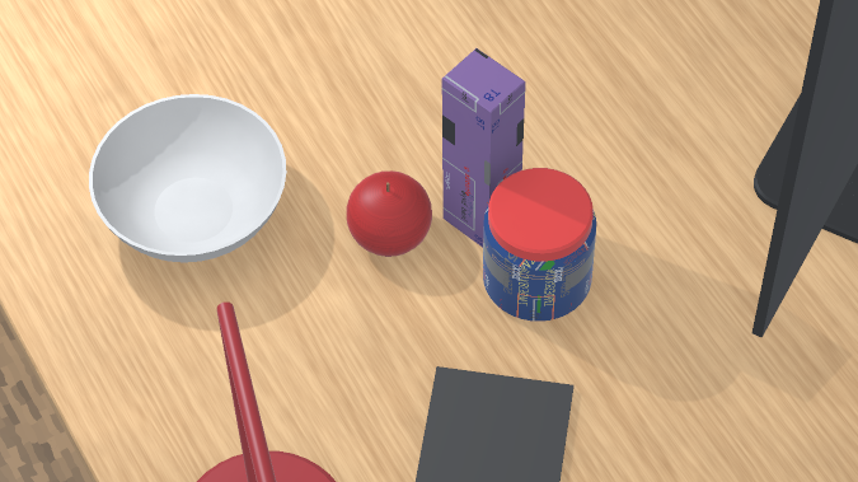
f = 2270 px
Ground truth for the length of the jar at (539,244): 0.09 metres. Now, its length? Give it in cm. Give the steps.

Real span = 9.0 cm (your figure)
No estimate is needed, so the answer is 9.0 cm.
